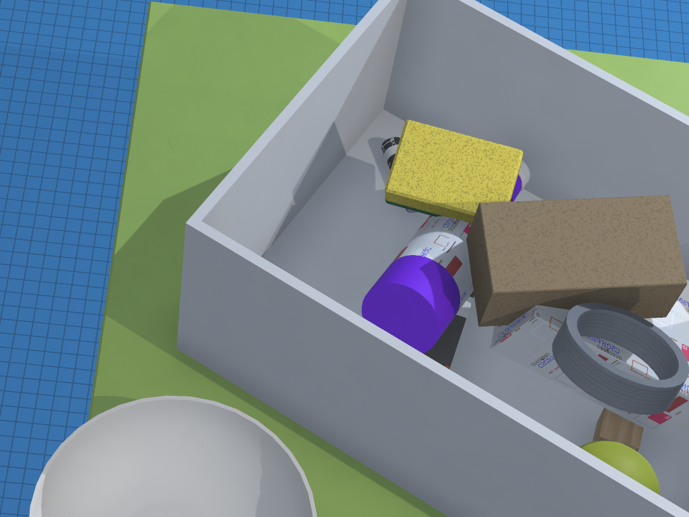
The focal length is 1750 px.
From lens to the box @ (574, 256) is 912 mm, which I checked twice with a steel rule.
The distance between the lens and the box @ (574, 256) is 912 mm.
